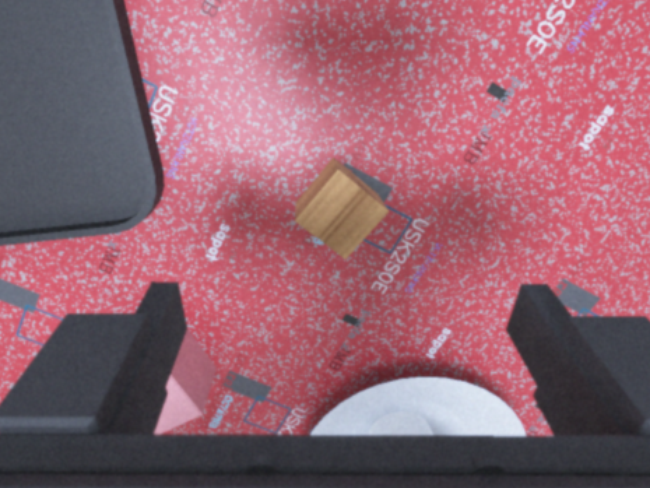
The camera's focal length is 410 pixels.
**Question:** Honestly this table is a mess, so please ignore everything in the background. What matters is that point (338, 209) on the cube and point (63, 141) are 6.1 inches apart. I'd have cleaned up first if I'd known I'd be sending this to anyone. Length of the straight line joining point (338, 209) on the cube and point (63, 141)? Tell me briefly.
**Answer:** Straight line: 6.1 inches.

